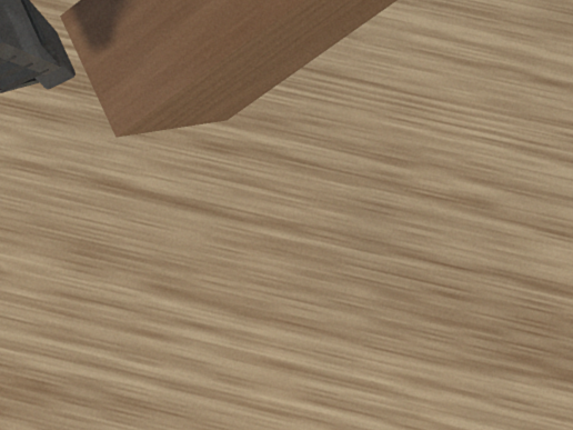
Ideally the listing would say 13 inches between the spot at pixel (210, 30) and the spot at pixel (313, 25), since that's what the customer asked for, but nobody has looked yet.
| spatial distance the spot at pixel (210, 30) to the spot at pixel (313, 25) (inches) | 0.6 |
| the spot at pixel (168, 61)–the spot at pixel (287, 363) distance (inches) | 10 |
